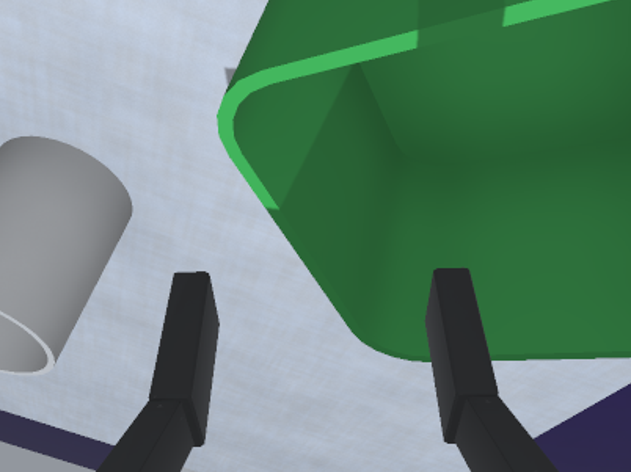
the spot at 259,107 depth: 15.7 cm.
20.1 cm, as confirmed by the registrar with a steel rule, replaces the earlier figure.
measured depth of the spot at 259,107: 20.1 cm.
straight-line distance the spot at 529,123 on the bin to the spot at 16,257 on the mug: 26.6 cm.
